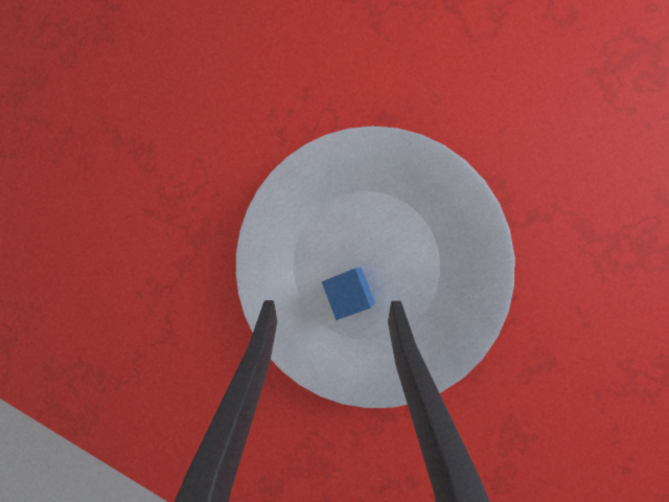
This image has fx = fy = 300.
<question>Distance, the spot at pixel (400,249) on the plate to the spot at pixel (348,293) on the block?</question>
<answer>The 3D distance between the spot at pixel (400,249) on the plate and the spot at pixel (348,293) on the block comes to 5.1 cm.</answer>
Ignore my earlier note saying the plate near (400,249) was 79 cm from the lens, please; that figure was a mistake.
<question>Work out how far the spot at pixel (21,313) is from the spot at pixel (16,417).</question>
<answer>The vector from the spot at pixel (21,313) to the spot at pixel (16,417) has a length of 212.6 cm.</answer>
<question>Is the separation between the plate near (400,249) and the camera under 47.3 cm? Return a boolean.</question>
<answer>True</answer>
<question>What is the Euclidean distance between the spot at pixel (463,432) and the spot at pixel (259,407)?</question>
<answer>The Euclidean distance from the spot at pixel (463,432) to the spot at pixel (259,407) measures 15.8 cm.</answer>
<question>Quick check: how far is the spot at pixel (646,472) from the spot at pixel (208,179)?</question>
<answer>The direct distance between the spot at pixel (646,472) and the spot at pixel (208,179) works out to 37.1 cm.</answer>
